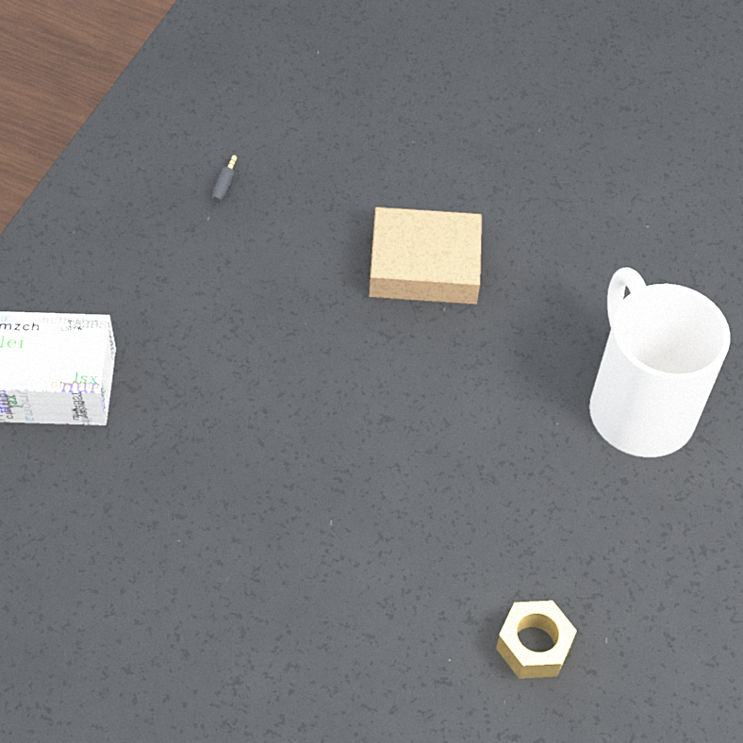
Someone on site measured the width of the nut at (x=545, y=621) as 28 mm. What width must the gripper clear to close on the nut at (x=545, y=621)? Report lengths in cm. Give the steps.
Physical size: about 2.8 cm (given)
Answer: 2.8 cm
